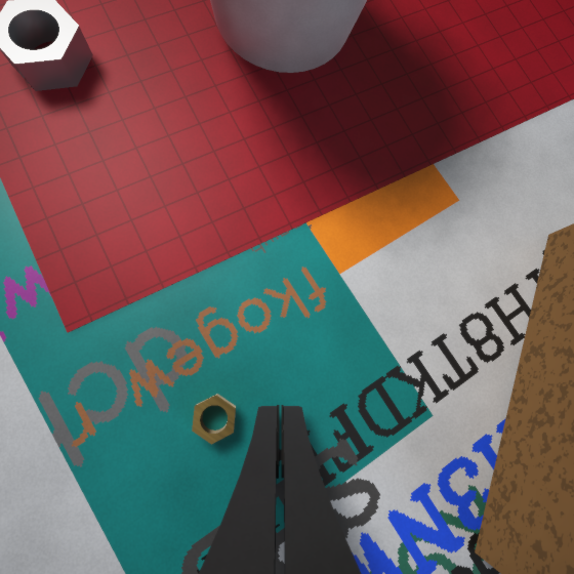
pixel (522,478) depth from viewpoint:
12 cm
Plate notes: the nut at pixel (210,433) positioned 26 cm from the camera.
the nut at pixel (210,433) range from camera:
26 cm
